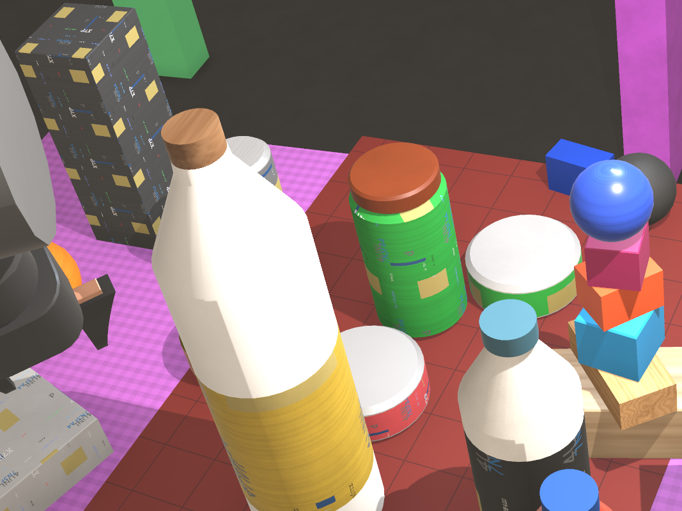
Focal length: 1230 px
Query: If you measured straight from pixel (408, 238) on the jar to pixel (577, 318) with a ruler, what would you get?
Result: 14.7 cm.
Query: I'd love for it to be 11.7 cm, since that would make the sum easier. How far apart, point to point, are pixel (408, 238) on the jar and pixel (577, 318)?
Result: 14.7 cm.
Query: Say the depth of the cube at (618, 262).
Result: 69.5 cm.
